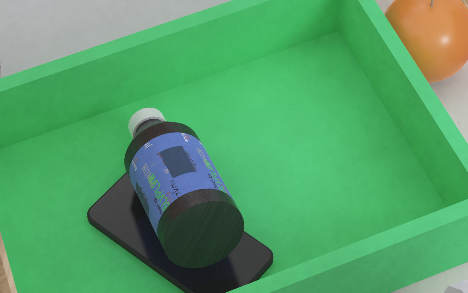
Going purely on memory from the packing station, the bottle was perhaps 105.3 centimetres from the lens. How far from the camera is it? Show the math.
Physical size ~ 6.1 cm
Edges: (142, 204), (215, 167)
Size in the image = sqrt((215 - 142)**2 + (204 - 167)**2) = 82 px
Focal length ~ 1410 px
Distance = focal length * physical size / size in the image = 1410 * 6.1 / 82 = 104.9 cm
